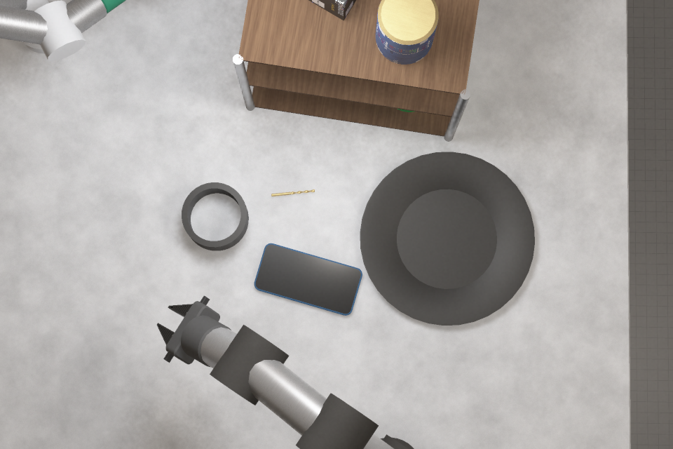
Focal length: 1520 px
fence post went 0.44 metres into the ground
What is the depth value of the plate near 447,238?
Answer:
2.2 metres
